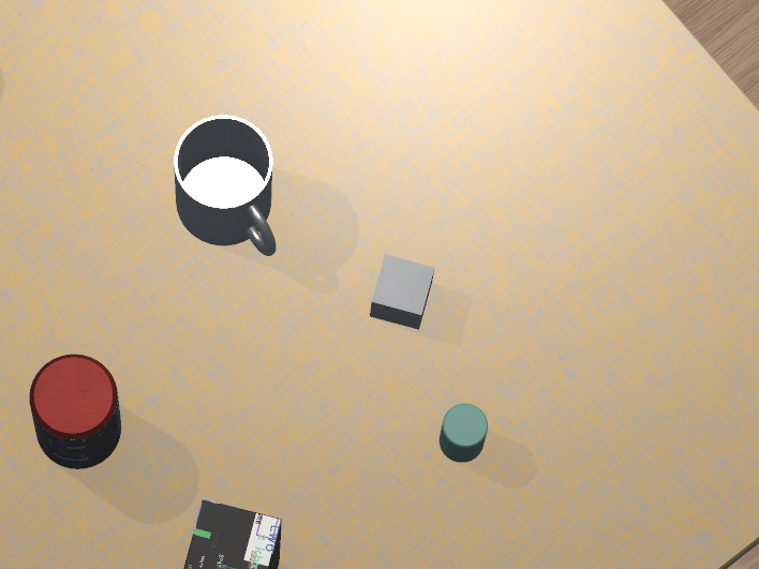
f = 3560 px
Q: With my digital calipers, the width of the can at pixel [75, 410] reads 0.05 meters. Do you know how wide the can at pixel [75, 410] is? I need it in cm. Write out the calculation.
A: True size ≈ 5.0 cm (your figure)
There's nothing to calculate: the width is 5.0 cm.
